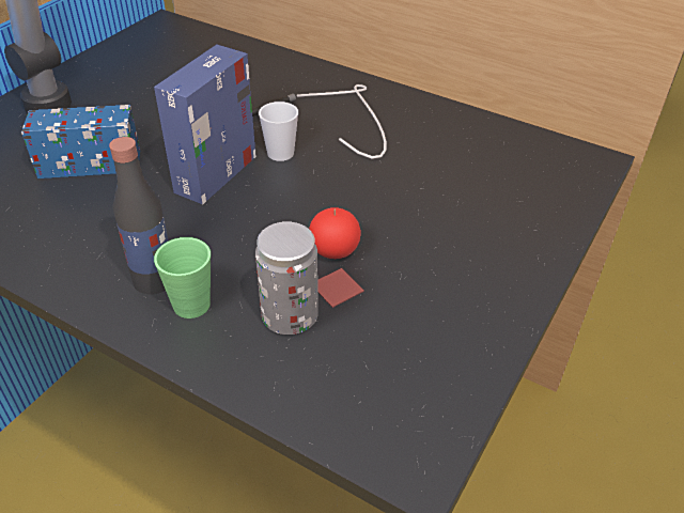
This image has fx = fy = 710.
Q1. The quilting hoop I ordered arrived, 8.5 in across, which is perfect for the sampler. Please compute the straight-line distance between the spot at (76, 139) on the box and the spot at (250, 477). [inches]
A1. 34.5 in

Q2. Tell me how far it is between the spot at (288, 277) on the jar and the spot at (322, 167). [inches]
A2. 15.5 in

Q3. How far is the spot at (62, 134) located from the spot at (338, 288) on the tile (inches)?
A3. 20.2 in

